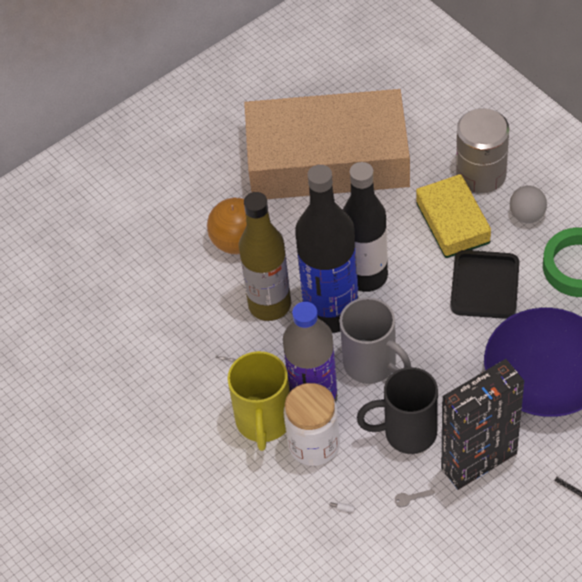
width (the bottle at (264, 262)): 6 centimetres
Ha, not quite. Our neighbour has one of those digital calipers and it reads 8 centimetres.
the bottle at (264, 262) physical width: 8 centimetres
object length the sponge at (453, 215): 16 centimetres
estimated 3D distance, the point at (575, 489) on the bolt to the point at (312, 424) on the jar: 48 centimetres
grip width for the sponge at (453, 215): 11 centimetres
